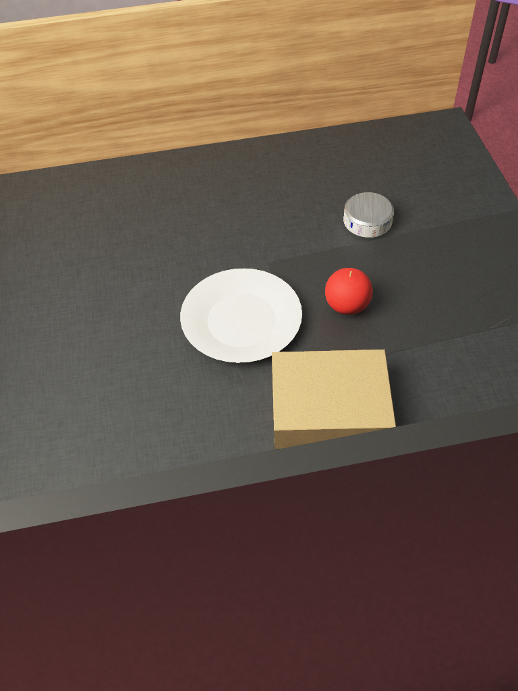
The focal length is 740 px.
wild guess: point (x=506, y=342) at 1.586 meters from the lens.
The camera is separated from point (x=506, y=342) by 1.137 meters.
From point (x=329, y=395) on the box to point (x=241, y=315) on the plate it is 0.229 meters.
